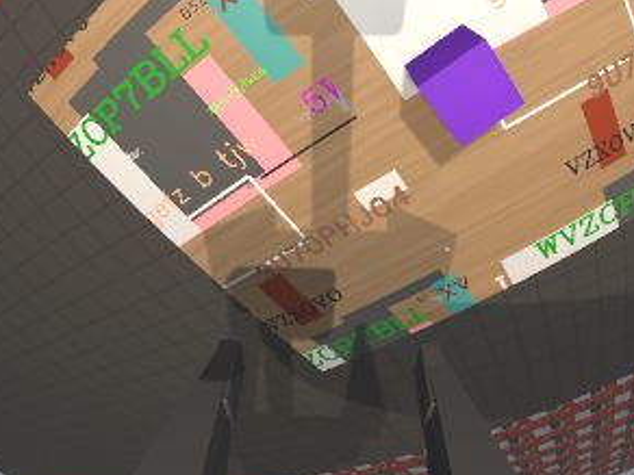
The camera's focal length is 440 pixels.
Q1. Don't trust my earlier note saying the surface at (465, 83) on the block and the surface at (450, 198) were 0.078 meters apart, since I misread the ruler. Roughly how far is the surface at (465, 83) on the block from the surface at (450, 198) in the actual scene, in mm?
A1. 101

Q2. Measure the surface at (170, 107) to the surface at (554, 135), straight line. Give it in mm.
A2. 240

